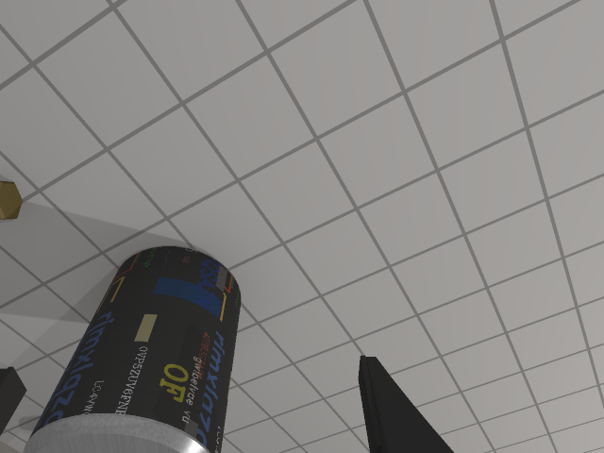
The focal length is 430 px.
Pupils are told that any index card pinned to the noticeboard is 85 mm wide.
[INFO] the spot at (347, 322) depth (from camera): 277 mm
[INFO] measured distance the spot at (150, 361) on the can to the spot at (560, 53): 218 mm
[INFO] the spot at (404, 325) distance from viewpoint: 279 mm
